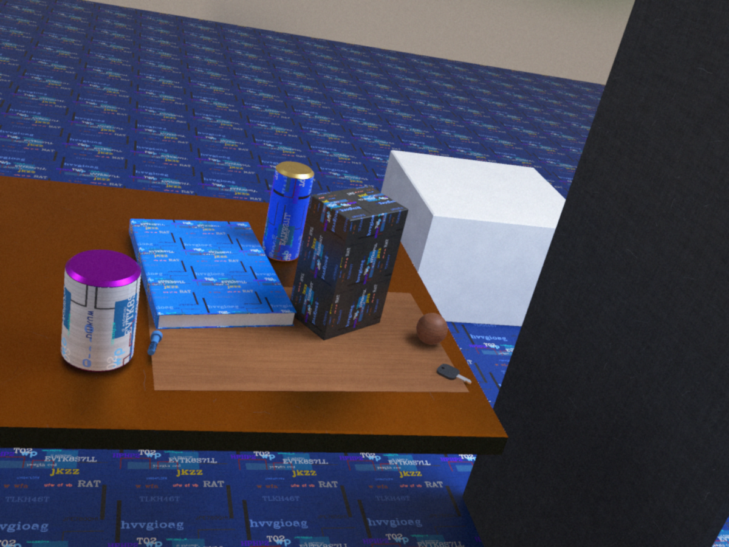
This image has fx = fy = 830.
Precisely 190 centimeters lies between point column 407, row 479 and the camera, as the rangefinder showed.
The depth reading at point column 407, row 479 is 190 centimeters.
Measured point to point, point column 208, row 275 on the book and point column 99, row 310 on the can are 24.8 centimeters apart.
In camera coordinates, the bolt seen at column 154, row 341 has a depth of 96.8 centimeters.
